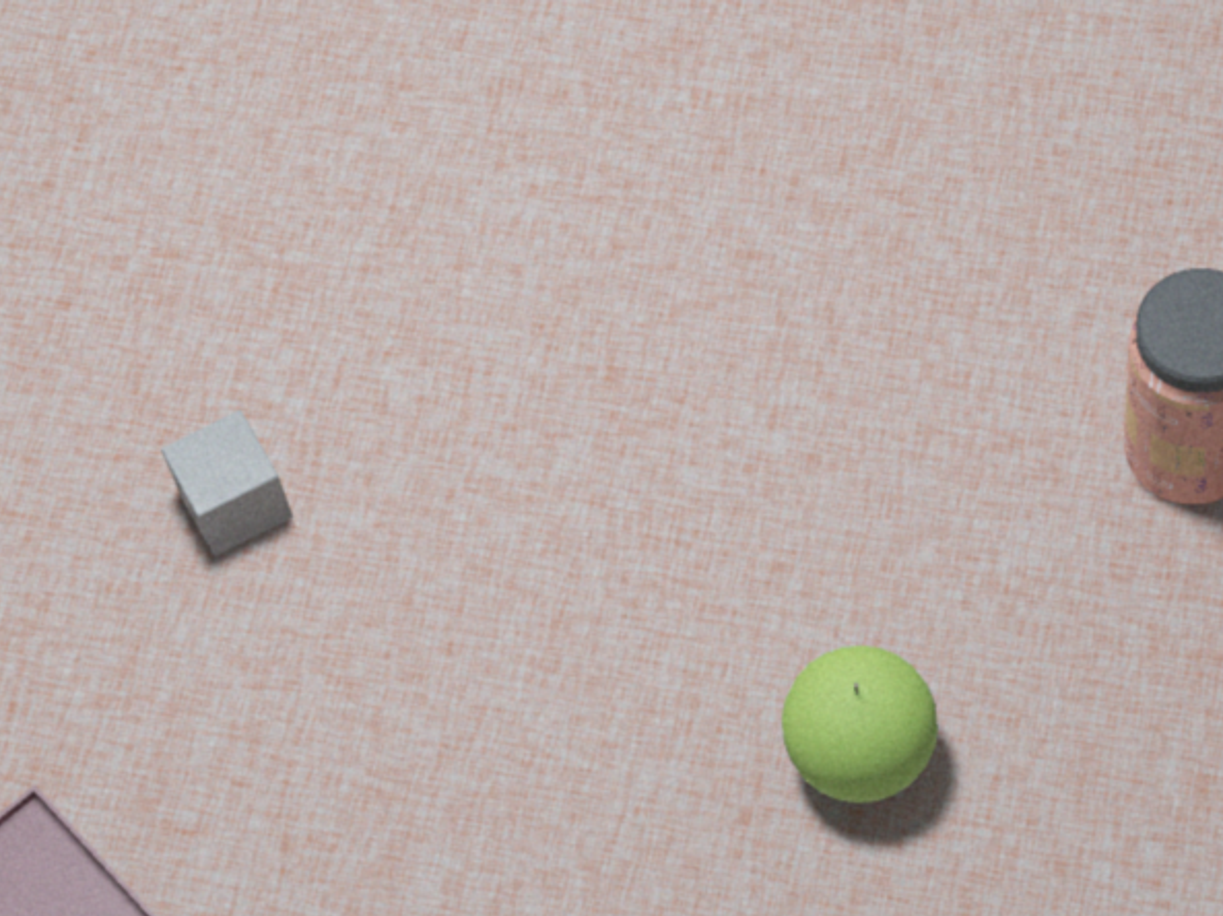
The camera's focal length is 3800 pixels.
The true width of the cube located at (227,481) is 5 centimetres.
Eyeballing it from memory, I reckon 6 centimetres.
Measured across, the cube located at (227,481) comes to 5 centimetres.
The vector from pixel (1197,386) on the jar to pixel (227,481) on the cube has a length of 51 centimetres.
